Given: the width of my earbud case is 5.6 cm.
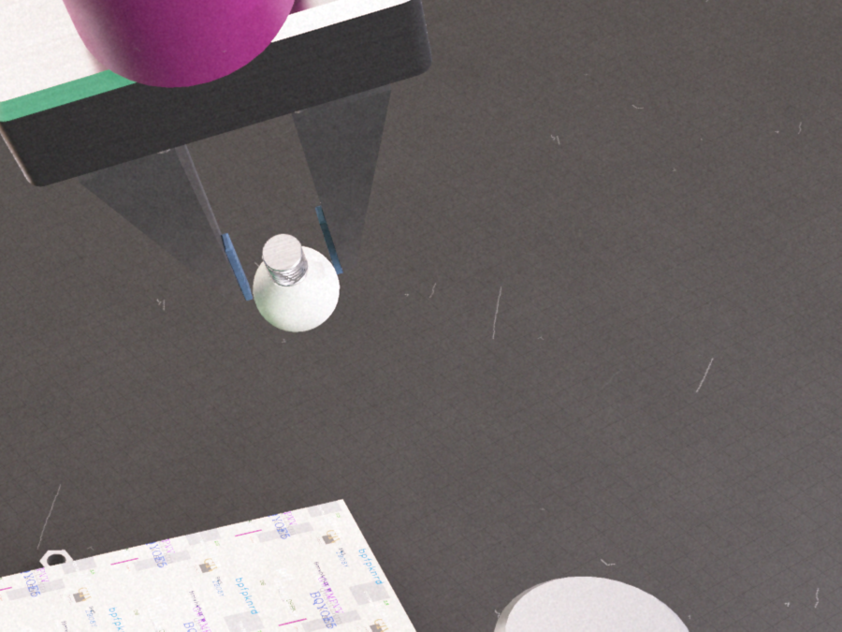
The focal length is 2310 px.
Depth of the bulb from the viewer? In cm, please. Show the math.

Actual span ≈ 2.5 cm
Edges: (259, 266), (332, 311)
Span in the image = √((332 − 259)² + (311 − 266)²) = 86 px
Depth = focal length × actual span ÷ span in the image = 2310 × 2.5 ÷ 86 = 67.2 cm
